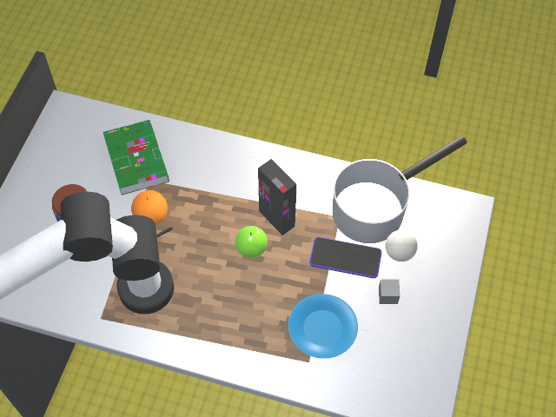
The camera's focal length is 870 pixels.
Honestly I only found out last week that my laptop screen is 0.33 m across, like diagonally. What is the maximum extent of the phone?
0.15 m
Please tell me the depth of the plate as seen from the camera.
1.86 m
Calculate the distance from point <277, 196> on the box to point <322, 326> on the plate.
0.29 m
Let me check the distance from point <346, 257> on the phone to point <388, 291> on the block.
0.13 m
